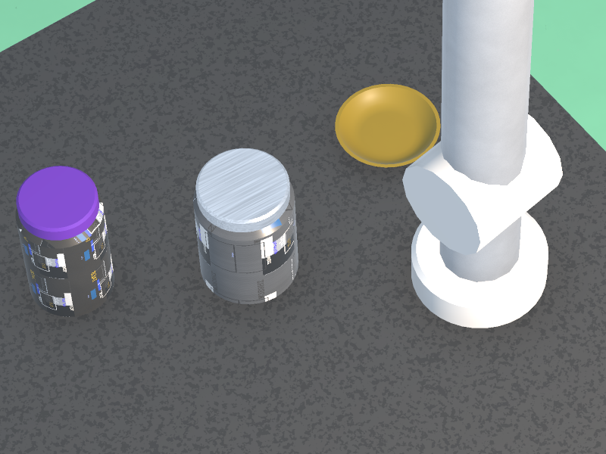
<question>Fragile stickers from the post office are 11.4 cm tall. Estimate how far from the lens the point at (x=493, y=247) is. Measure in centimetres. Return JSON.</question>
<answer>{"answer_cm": 206}</answer>
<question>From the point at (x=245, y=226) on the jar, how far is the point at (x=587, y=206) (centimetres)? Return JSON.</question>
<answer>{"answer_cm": 30}</answer>
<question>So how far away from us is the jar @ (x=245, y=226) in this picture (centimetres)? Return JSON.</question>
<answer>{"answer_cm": 204}</answer>
